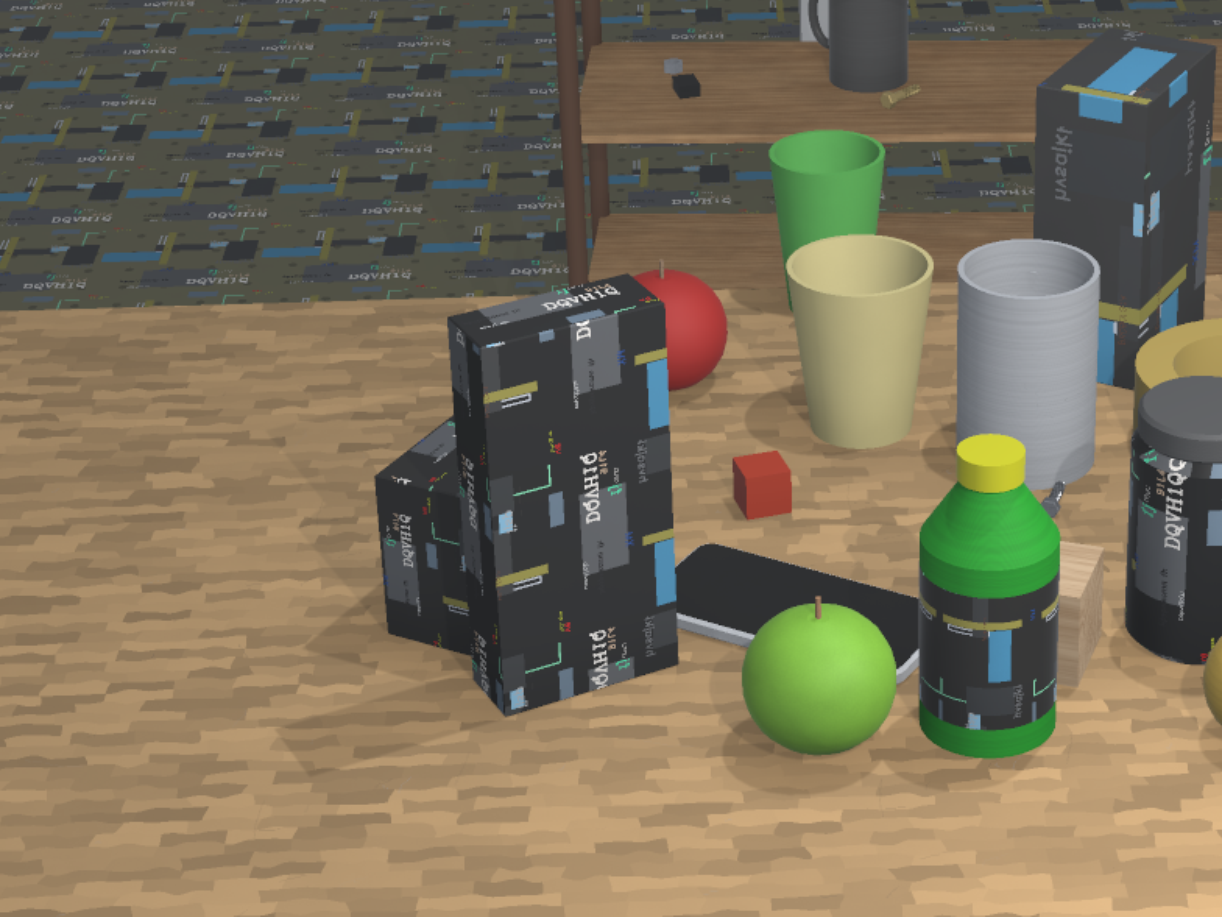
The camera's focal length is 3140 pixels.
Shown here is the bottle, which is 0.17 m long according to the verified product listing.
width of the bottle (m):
0.07
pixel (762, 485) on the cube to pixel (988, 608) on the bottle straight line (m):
0.29
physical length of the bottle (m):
0.17
